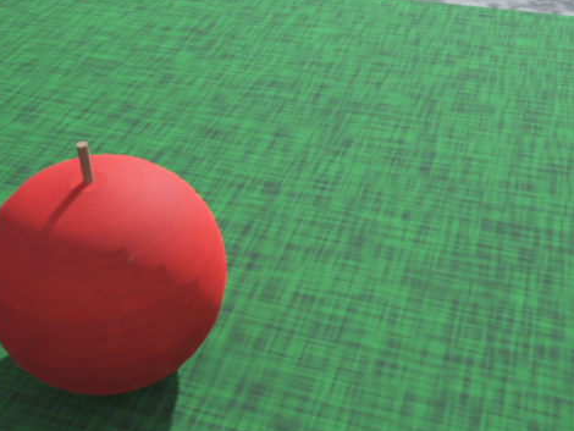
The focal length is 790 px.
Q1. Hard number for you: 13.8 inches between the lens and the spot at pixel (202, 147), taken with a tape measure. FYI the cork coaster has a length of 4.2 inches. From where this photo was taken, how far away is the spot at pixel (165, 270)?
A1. 8.1 inches from the camera.

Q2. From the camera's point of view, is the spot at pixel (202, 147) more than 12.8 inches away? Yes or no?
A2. yes

